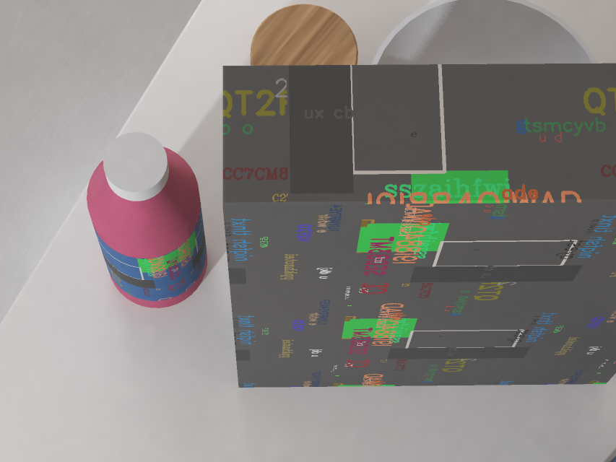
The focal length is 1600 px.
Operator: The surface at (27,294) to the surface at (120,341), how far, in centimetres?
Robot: 5.9 cm.
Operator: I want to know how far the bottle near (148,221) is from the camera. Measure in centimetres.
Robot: 77.1 cm.
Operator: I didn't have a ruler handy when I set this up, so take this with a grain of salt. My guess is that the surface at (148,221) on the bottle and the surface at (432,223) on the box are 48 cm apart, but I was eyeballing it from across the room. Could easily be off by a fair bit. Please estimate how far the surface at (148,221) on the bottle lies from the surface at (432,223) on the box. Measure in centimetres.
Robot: 20.5 cm.
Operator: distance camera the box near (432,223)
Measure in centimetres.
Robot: 60.8 cm.
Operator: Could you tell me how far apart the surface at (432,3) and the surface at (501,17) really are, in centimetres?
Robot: 4.3 cm.
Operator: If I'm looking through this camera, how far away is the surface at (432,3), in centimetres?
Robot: 91.1 cm.
